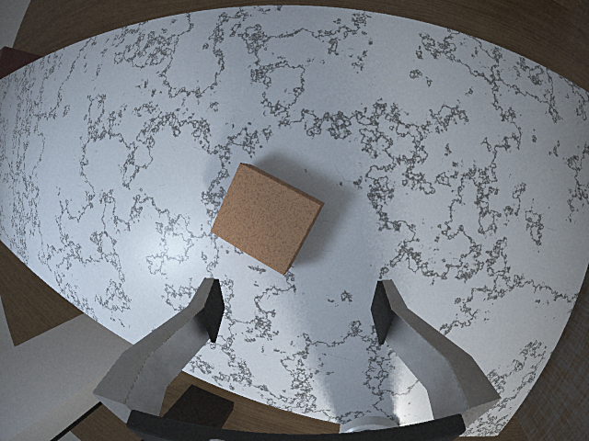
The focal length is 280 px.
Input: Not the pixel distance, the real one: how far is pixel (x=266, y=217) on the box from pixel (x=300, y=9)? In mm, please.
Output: 247 millimetres.
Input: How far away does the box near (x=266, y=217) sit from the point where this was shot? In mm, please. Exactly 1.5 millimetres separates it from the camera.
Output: 1.5 millimetres can't be right. It looks like about 267 millimetres.
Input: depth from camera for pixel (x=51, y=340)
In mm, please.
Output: 1039 millimetres.
